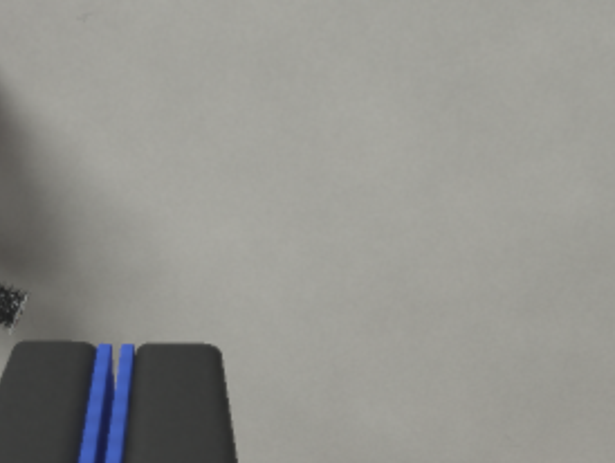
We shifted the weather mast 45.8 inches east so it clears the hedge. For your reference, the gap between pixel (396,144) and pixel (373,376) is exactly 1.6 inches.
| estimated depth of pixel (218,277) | 4.9 inches |
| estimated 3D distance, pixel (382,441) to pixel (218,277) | 1.6 inches |
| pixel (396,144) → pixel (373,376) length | 1.6 inches |
